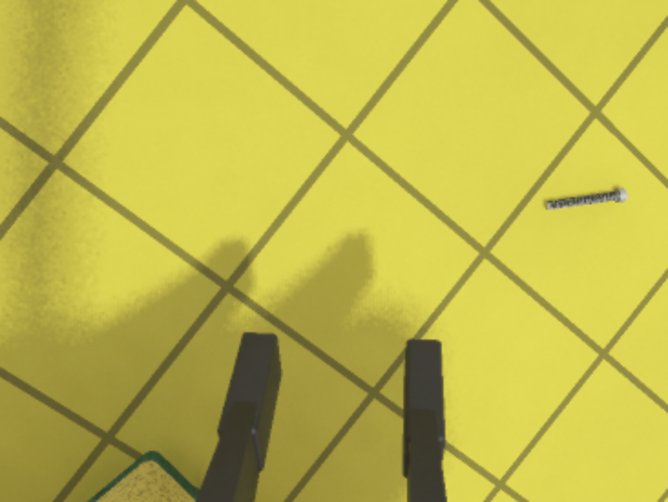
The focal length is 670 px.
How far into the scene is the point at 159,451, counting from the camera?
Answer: Around 0.199m.
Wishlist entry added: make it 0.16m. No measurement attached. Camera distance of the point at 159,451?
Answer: Around 0.199m.
